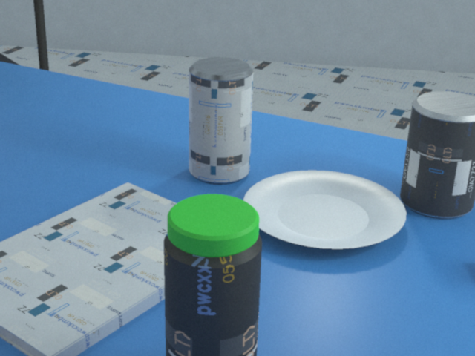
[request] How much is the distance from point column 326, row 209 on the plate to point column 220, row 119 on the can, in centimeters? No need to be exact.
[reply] 14 cm
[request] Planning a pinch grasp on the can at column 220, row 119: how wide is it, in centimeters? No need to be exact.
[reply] 6 cm
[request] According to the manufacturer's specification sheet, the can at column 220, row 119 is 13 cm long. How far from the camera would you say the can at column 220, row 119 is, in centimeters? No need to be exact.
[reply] 78 cm
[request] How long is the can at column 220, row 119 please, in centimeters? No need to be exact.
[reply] 13 cm
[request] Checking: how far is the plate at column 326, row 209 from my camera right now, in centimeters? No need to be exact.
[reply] 76 cm
